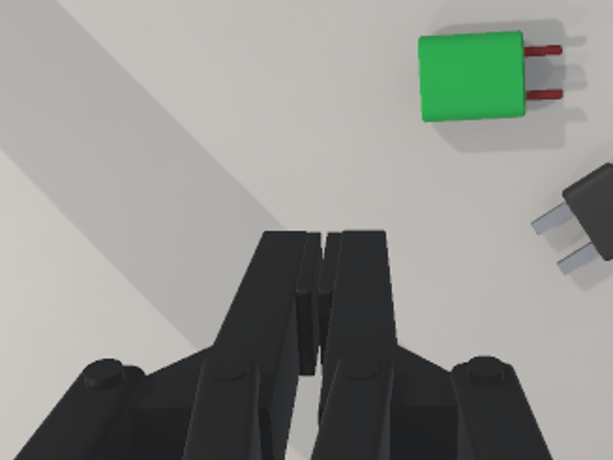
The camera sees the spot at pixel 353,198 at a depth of 42 centimeters.
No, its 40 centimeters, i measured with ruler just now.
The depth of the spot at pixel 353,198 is 40 centimeters.
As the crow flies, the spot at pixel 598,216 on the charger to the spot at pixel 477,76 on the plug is 8 centimeters.
